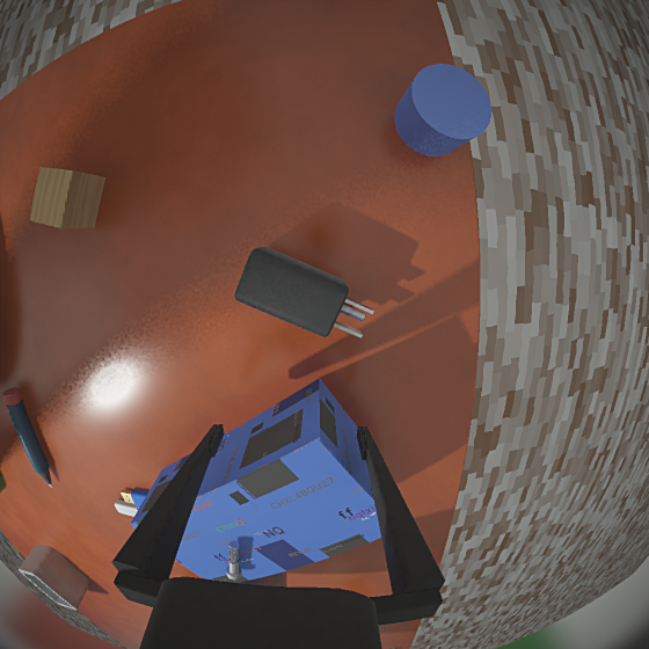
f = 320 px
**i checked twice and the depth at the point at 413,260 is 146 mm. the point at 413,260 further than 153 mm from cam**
No.

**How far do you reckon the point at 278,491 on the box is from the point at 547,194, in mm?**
952

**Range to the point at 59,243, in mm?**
138

